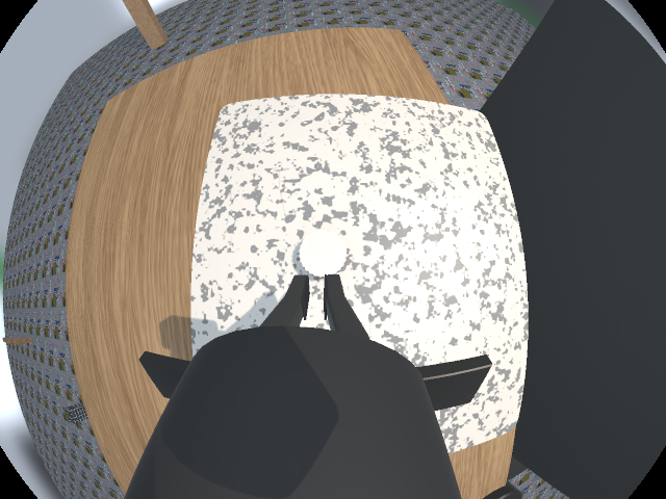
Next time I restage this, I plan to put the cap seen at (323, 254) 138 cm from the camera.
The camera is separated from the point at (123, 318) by 19.2 cm.
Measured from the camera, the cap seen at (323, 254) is 19.4 cm away.
